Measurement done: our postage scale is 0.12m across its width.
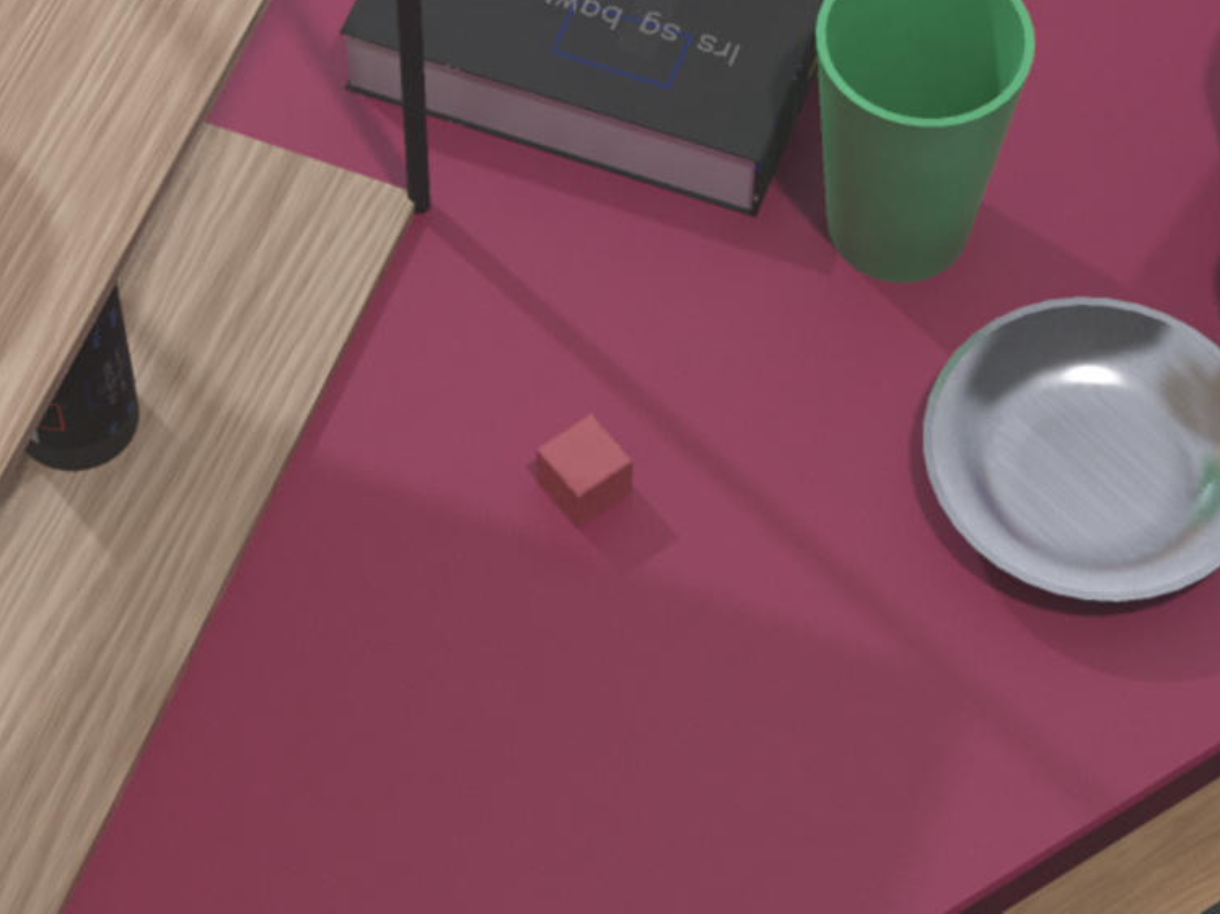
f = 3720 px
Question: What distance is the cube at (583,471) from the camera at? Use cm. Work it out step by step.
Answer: Actual size ≈ 2.8 cm
Endpoints: (549, 494), (620, 447)
Size in the image = sqrt((620 - 549)^2 + (494 - 447)^2) = 85 px
Depth = focal length * actual size / size in the image = 3720 * 2.8 / 85 = 122.5 cm
